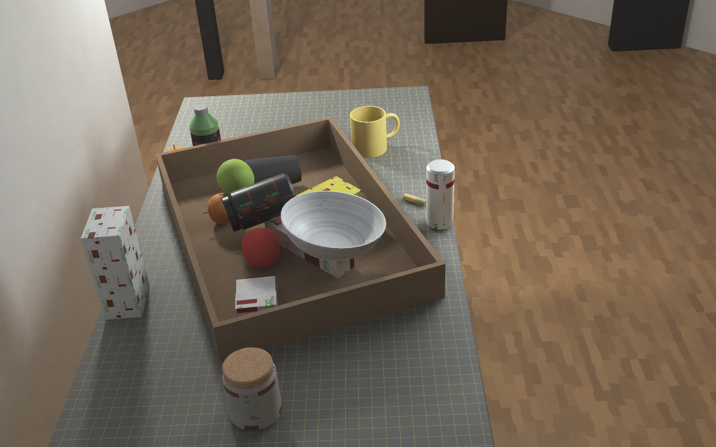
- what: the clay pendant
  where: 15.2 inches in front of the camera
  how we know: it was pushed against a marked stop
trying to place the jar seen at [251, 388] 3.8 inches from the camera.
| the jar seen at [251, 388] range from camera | 44.2 inches. |
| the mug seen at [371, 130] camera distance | 69.7 inches. |
